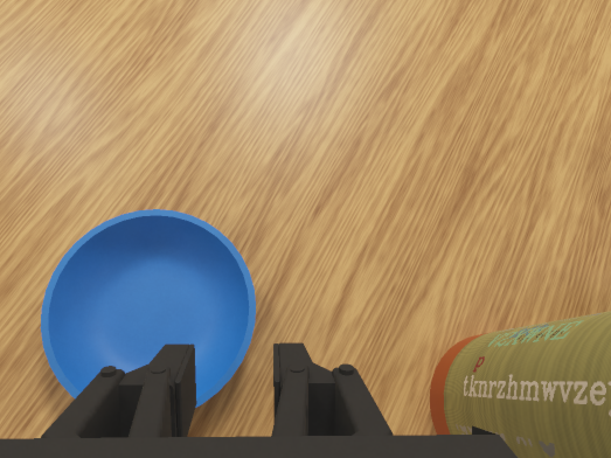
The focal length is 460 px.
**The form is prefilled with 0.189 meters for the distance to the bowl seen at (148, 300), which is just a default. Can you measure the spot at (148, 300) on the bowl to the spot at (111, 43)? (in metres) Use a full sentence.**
From the spot at (148, 300) on the bowl to the spot at (111, 43) it is 0.15 meters.

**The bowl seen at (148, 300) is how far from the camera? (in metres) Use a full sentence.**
Measured from the camera, the bowl seen at (148, 300) is 0.21 meters away.

